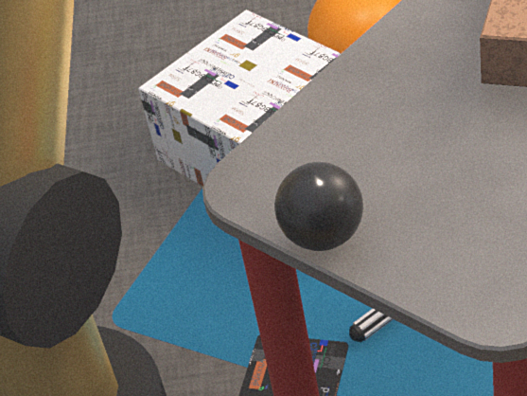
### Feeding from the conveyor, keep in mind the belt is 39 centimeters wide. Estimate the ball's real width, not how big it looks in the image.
3 centimeters

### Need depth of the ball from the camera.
43 centimeters

